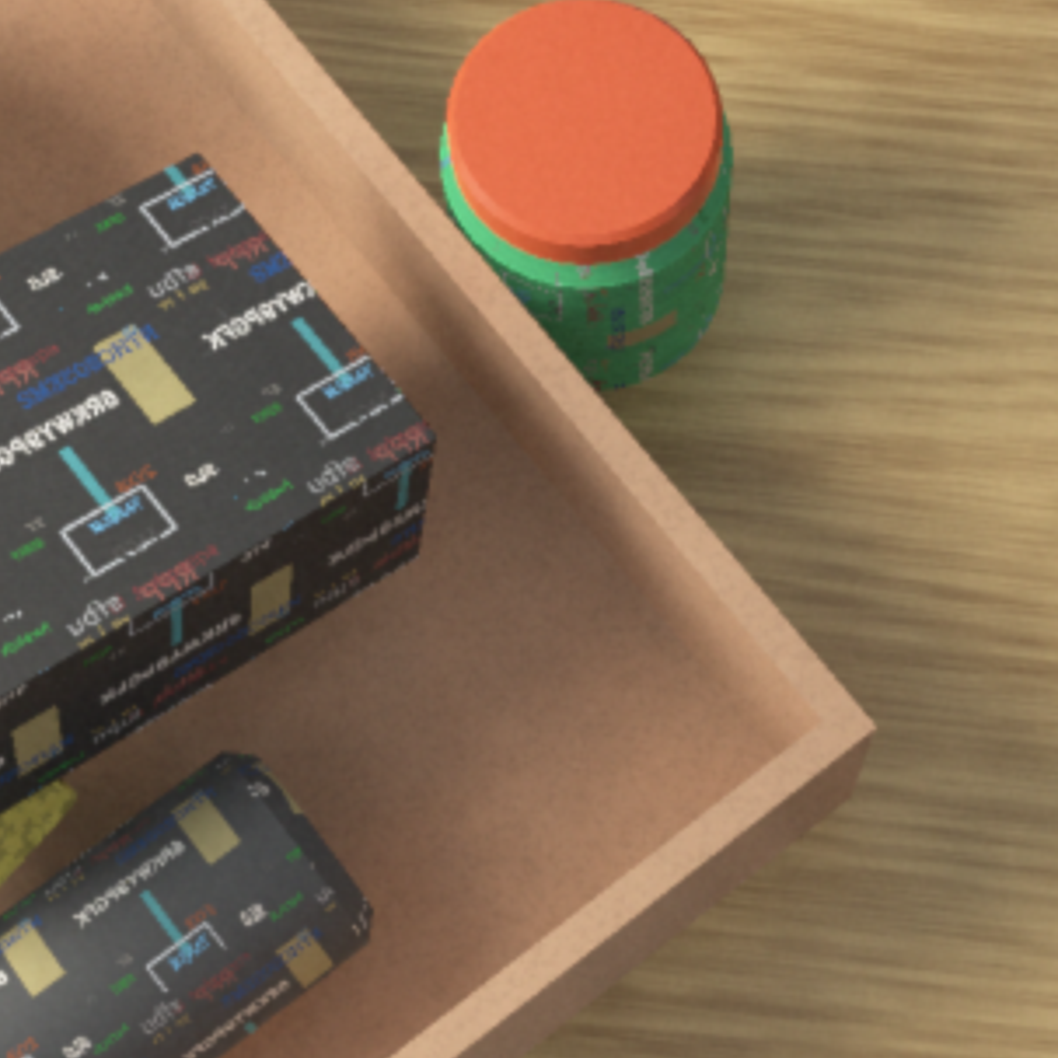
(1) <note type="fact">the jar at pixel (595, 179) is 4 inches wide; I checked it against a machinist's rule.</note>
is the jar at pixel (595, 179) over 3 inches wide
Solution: yep
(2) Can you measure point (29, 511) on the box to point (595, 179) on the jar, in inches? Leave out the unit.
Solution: 7
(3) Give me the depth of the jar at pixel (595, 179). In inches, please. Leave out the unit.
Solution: 25
